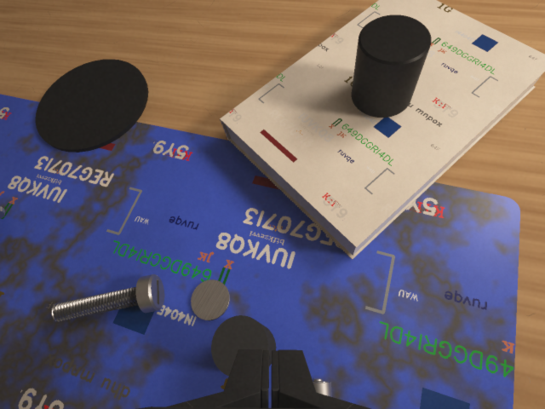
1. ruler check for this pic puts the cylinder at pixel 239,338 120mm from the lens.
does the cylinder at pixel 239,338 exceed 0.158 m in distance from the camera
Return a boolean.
false
